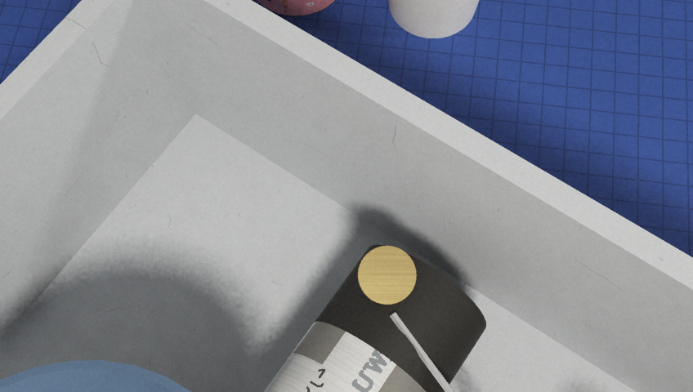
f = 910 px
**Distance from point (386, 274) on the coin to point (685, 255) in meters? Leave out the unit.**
0.11

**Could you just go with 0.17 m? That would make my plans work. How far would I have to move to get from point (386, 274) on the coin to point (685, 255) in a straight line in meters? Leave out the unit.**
0.11

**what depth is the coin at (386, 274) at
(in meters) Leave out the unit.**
0.352

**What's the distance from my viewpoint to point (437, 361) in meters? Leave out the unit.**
0.353

